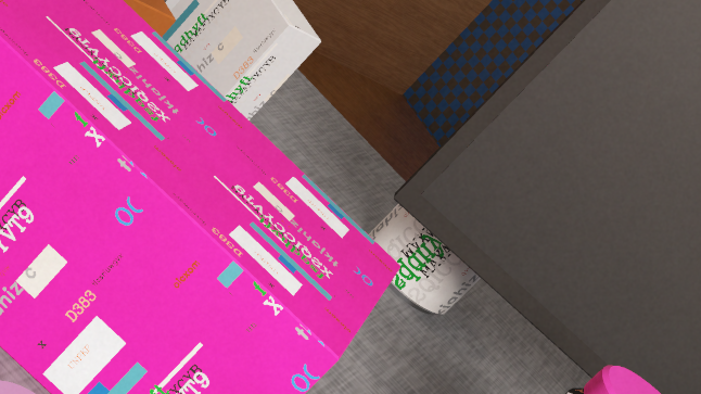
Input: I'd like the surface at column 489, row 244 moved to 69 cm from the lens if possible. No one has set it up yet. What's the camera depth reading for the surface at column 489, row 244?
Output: 90 cm
